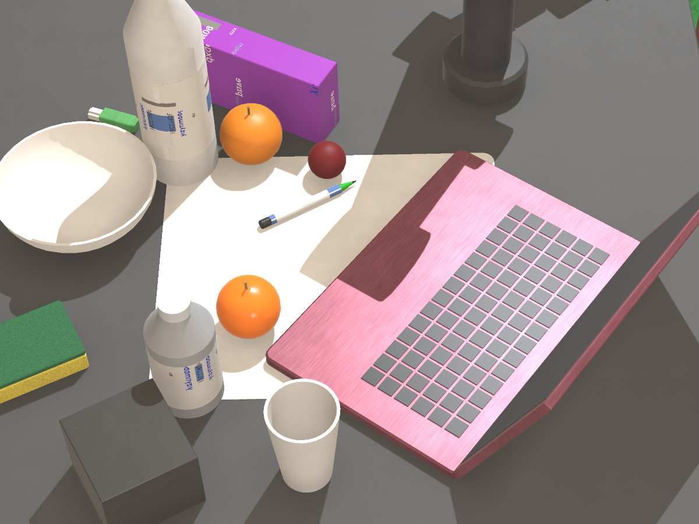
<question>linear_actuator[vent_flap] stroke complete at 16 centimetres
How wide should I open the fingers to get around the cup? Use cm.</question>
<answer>6 centimetres</answer>
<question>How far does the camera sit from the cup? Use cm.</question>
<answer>140 centimetres</answer>
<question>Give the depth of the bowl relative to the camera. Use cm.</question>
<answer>163 centimetres</answer>
